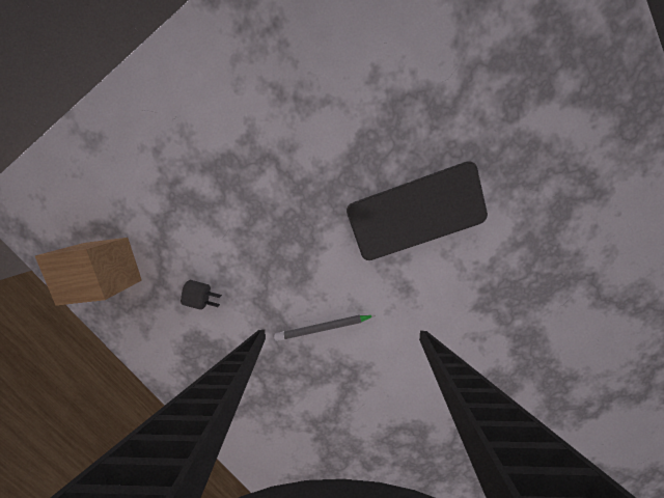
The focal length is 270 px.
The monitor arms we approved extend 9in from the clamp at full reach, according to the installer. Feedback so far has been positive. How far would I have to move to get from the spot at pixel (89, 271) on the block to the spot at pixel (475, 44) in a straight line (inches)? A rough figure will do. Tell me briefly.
Around 17in.
